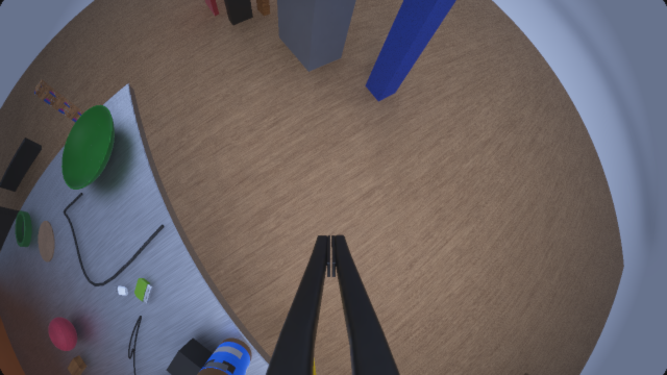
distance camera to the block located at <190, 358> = 22.4 centimeters
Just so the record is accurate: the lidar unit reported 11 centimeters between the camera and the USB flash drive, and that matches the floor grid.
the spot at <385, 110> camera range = 146.6 centimeters
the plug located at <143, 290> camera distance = 26.6 centimeters
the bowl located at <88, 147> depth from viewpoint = 29.6 centimeters
